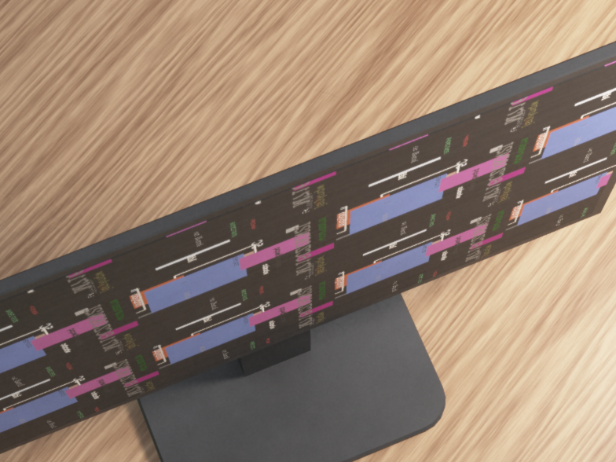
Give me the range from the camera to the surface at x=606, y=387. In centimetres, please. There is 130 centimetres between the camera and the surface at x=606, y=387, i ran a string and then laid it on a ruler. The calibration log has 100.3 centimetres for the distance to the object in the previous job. 130 centimetres
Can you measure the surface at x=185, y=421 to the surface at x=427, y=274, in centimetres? about 24.5 centimetres
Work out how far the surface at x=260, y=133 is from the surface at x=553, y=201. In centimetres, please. about 32.7 centimetres
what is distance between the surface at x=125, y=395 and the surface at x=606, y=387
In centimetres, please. about 40.3 centimetres
